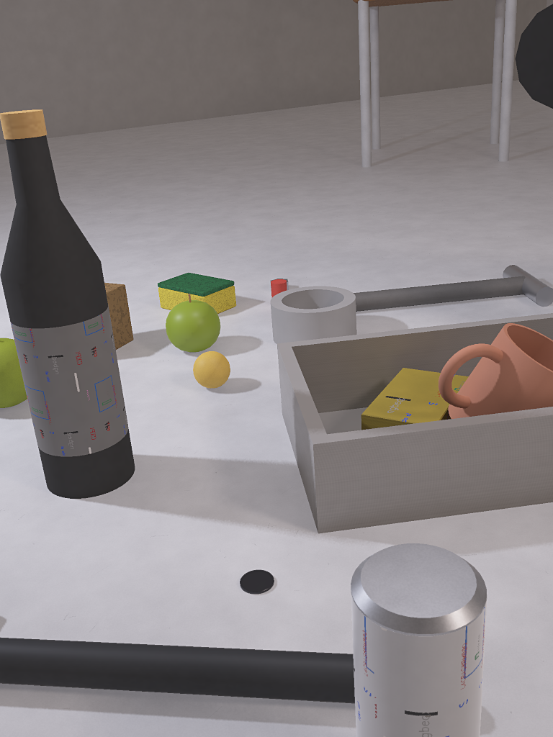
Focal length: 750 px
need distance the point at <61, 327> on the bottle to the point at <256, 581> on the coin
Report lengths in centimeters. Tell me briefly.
Somewhere around 23.6 centimetres.
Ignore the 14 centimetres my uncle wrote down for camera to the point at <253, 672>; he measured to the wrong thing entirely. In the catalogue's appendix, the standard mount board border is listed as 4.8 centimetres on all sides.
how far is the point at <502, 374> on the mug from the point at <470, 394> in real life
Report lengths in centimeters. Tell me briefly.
Close to 3.3 centimetres.
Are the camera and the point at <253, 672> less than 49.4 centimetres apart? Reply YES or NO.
YES
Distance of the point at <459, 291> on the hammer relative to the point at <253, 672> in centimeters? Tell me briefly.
Around 69.5 centimetres, point to point.
